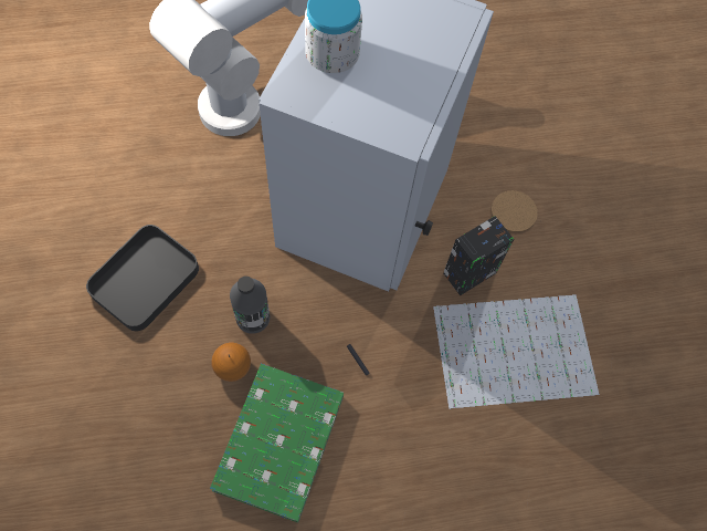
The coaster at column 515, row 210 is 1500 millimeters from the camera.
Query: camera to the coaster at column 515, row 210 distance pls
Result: 1500 millimeters
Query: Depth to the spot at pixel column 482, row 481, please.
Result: 1293 millimeters
